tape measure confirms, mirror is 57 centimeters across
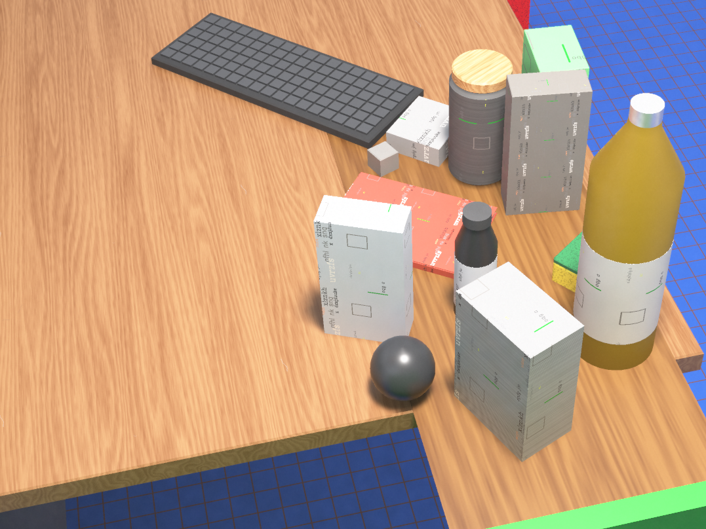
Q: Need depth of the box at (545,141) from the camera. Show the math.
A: Real size ≈ 9.4 cm
Opposite edges: (503, 140), (586, 144)
Apparent size = √((586 - 503)² + (144 - 140)²) = 83 px
Focal length ≈ 1220 px
Depth = focal length × real size / apparent size = 1220 × 9.4 / 83 = 138.2 cm
